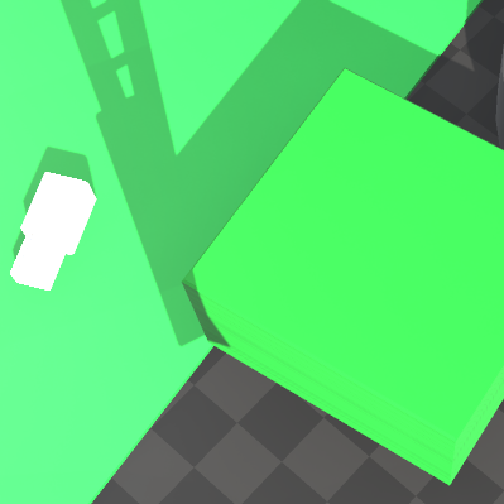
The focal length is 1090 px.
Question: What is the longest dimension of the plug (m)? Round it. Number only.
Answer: 0.04

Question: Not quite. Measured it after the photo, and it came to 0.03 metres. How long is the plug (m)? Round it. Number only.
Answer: 0.03

